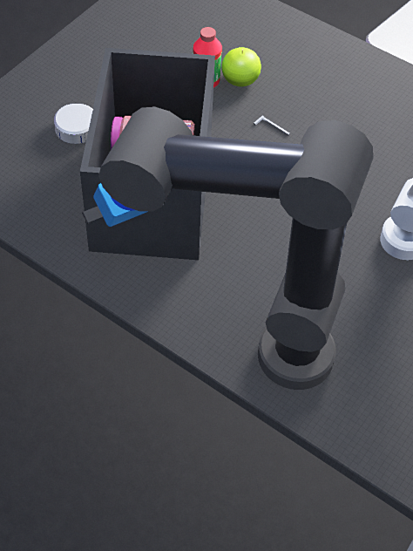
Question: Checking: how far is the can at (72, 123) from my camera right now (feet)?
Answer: 6.2

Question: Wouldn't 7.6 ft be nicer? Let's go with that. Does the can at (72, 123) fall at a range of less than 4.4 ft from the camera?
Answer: no

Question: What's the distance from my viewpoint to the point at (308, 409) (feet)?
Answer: 5.2

